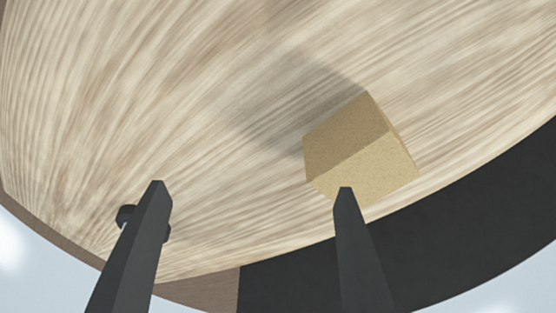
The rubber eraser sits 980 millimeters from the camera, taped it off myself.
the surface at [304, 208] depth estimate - 292 millimeters.
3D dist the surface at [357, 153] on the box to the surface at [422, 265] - 545 millimeters.
